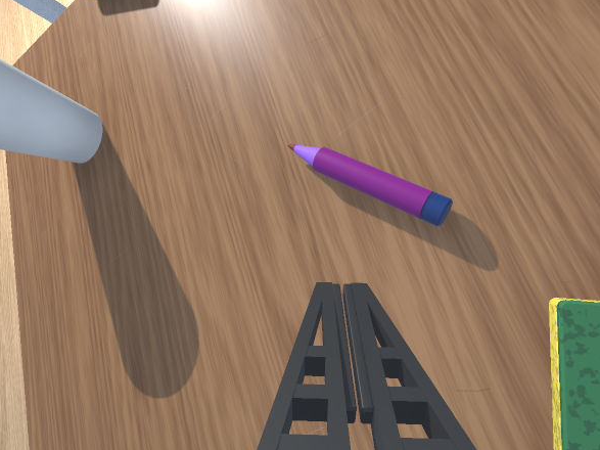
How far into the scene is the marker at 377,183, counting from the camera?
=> 18.8 cm
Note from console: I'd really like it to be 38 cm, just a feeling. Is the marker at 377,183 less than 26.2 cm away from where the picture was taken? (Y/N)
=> Y
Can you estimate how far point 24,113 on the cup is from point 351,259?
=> 26.1 cm
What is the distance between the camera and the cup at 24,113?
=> 26 cm
